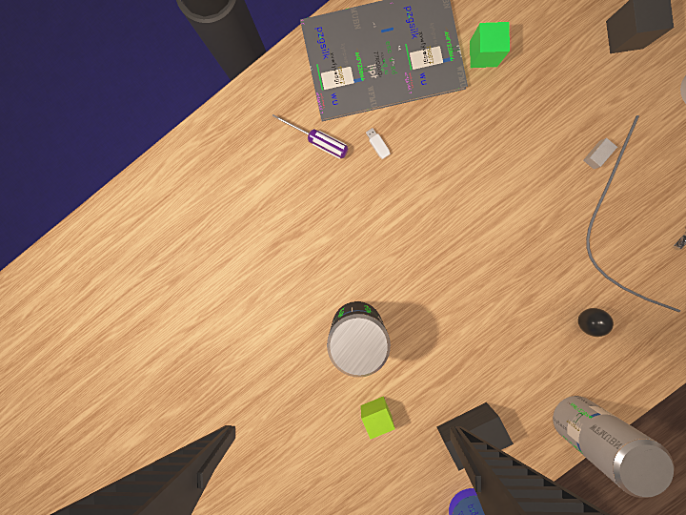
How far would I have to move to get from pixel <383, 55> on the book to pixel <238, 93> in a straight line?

Just about 21.7 cm.

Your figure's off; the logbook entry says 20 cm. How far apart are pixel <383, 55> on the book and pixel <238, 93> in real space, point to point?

20 cm

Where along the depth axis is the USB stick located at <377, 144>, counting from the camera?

44.9 cm from the camera.

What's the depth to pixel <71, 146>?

Depth: 122 cm.

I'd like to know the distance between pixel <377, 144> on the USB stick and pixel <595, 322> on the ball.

I get 35.3 cm.

